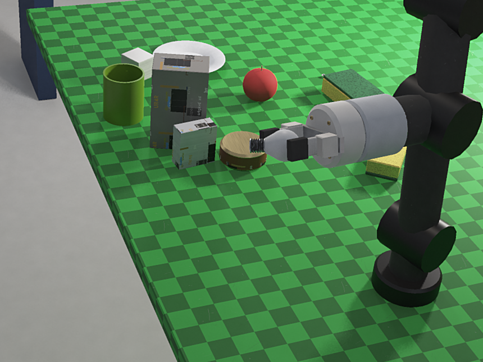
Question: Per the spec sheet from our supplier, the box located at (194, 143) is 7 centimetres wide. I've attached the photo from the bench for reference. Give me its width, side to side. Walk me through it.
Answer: True size = 7.0 cm (given)
There's nothing to calculate: the width is 7.0 cm.
